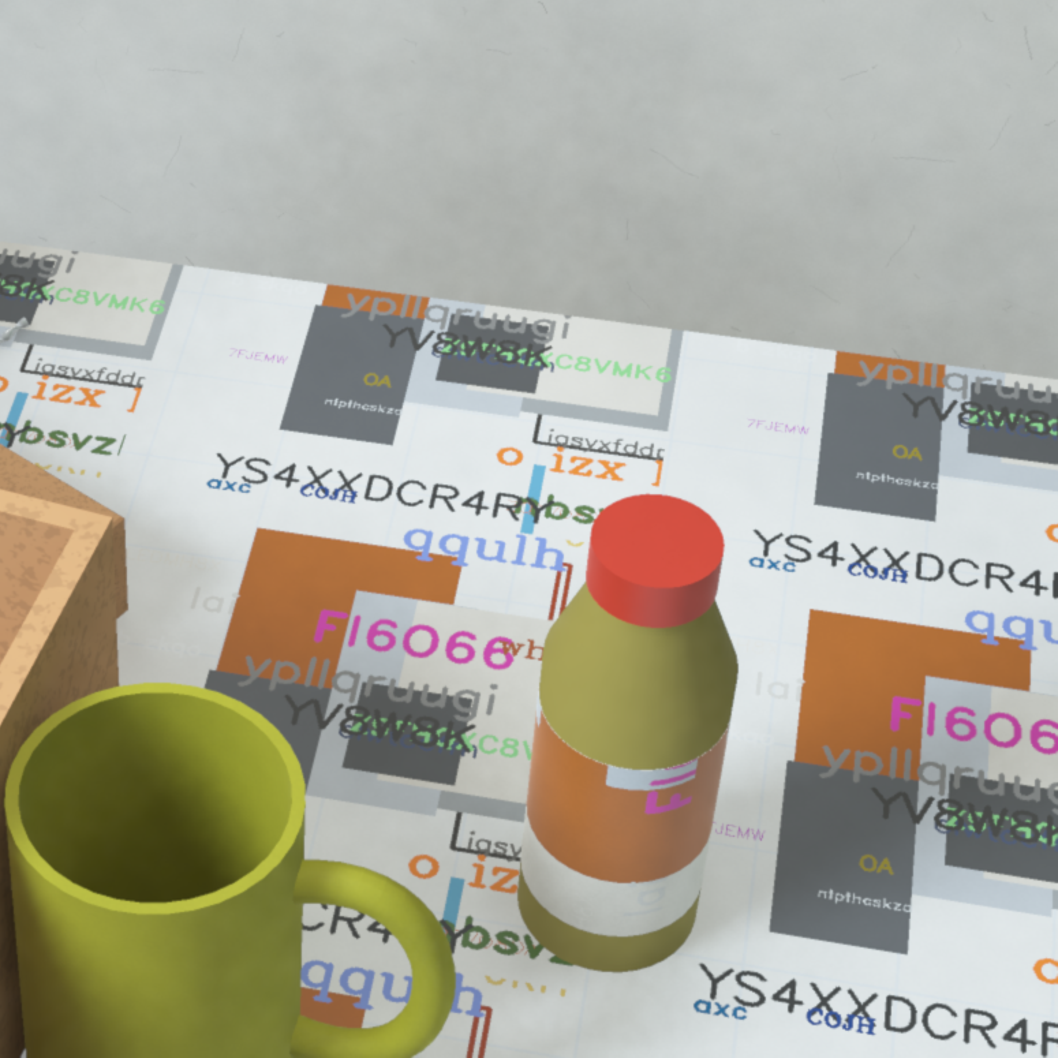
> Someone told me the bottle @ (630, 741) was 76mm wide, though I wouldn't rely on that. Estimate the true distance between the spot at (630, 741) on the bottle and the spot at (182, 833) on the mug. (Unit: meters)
0.109
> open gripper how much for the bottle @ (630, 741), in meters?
0.045
